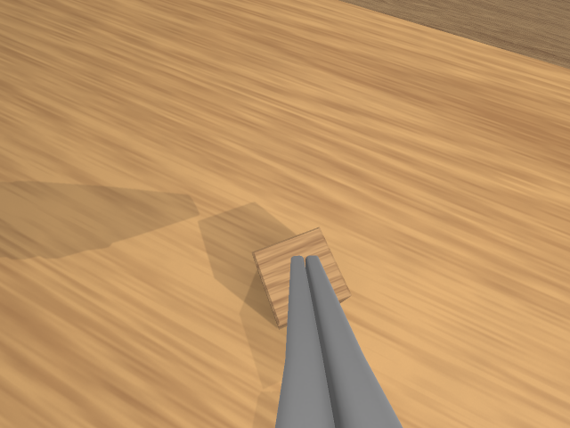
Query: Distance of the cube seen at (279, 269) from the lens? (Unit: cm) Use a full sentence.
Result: In camera coordinates, the cube seen at (279, 269) has a depth of 16.7 cm.
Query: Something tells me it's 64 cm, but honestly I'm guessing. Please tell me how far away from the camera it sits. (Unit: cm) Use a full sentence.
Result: Along the camera's viewing axis, the cube seen at (279, 269) is 16.7 cm out.
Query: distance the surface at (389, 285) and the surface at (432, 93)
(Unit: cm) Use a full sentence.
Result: The distance from the surface at (389, 285) to the surface at (432, 93) is 19.6 cm.
